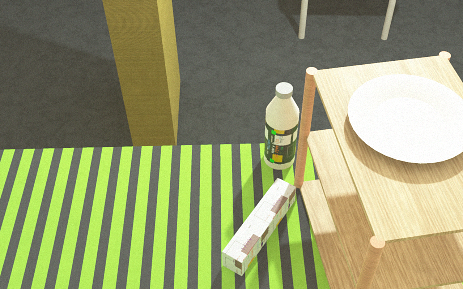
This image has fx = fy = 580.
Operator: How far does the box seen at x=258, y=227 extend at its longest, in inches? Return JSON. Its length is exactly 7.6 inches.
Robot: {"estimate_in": 7.6}
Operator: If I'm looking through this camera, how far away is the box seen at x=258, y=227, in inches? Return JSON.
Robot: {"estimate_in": 39.6}
